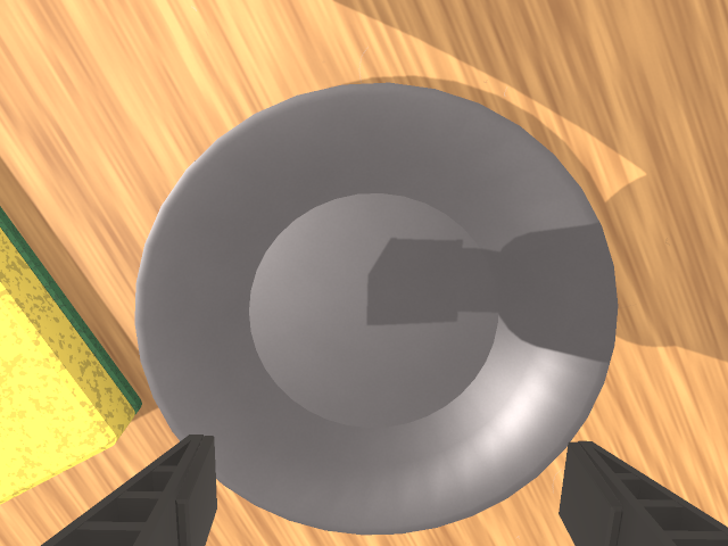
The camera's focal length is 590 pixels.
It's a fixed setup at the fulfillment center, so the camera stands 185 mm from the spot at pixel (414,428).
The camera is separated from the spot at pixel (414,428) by 185 mm.
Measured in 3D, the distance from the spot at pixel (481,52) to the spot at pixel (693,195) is 72 mm.
